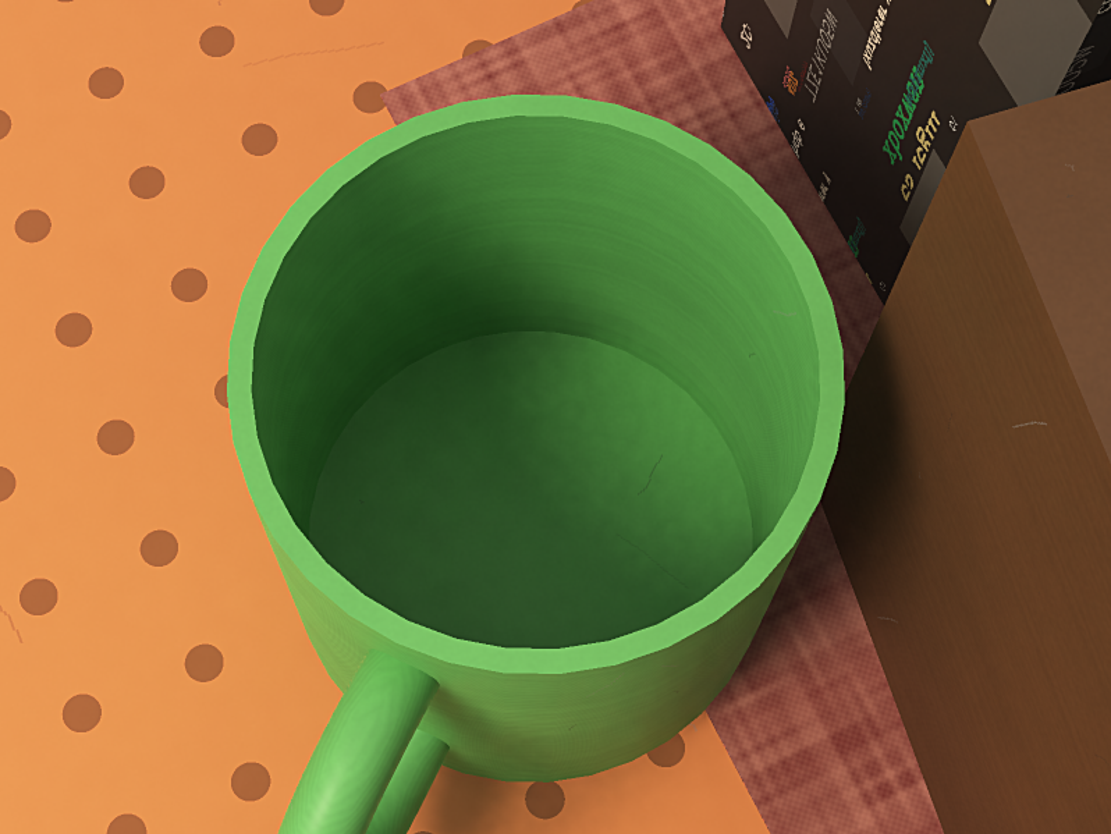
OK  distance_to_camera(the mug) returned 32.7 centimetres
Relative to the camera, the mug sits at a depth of 32.7 centimetres.
